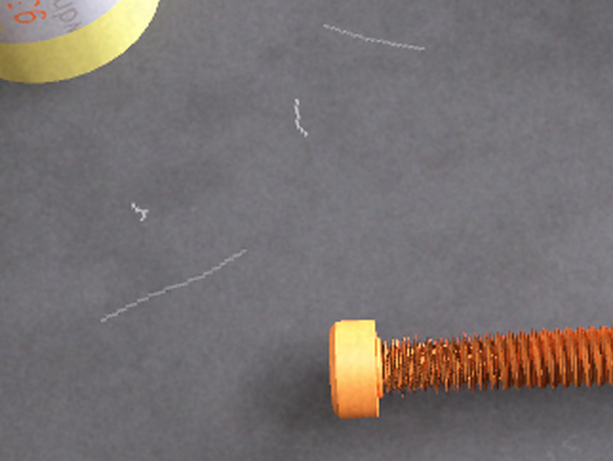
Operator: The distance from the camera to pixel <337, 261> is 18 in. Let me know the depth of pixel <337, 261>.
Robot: 18 in
